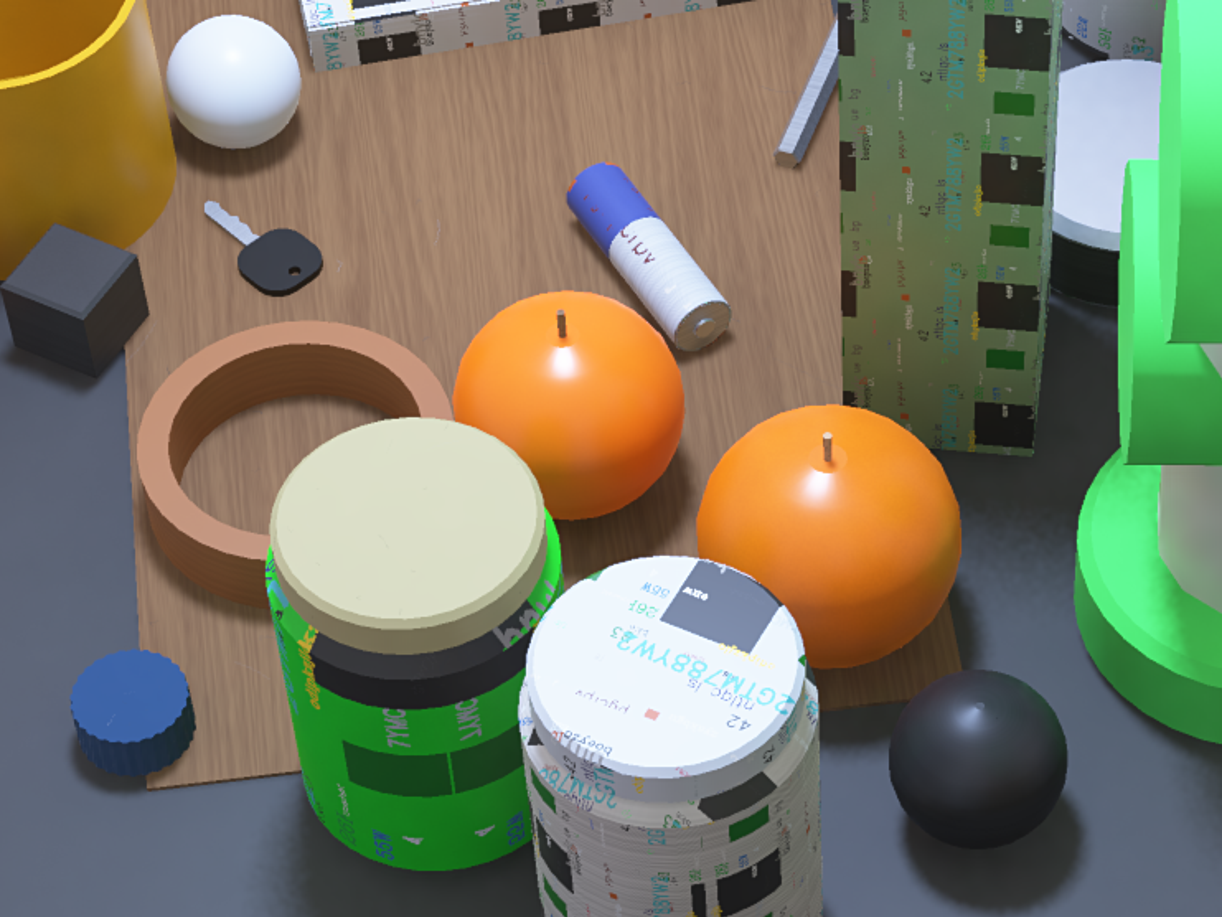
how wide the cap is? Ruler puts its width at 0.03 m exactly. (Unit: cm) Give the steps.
True size ≈ 3.0 cm, as given
So the width is 3.0 cm.
